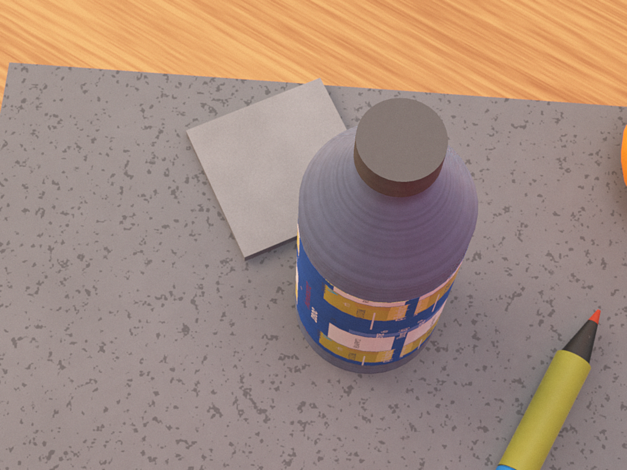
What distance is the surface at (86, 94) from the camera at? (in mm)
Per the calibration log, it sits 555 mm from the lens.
555
